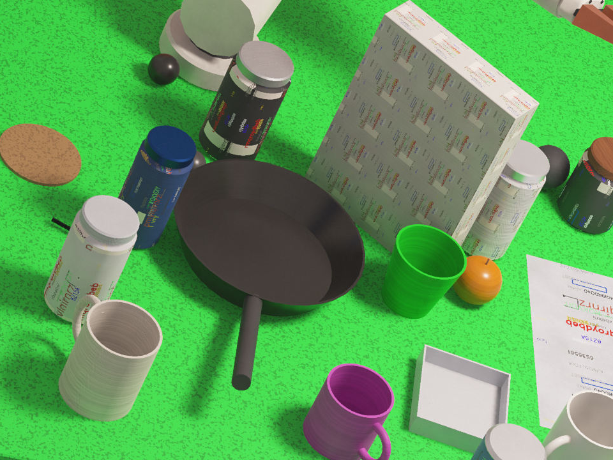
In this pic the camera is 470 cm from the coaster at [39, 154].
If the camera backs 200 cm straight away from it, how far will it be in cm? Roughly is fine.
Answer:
That would be 670 cm.
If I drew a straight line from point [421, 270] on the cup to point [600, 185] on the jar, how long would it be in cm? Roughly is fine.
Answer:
I get 41 cm.
